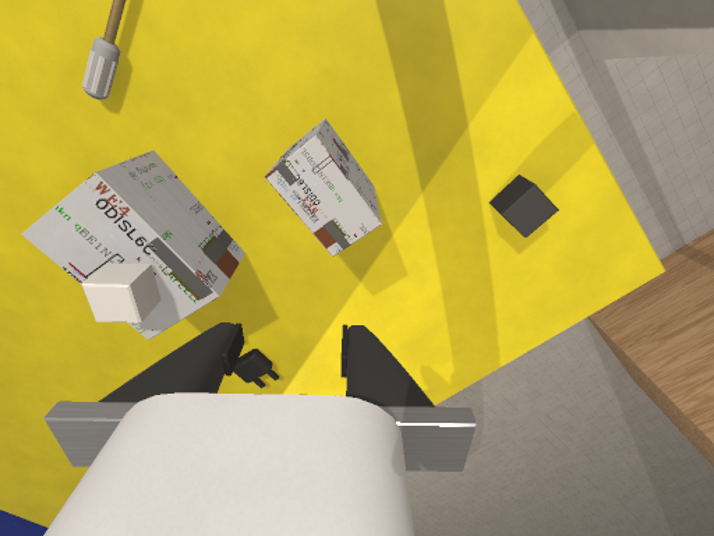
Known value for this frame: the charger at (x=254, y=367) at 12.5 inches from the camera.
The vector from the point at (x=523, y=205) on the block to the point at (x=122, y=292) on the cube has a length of 9.7 inches.
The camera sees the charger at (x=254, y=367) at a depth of 12.5 inches.
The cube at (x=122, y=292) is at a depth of 7.5 inches.
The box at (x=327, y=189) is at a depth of 7 inches.
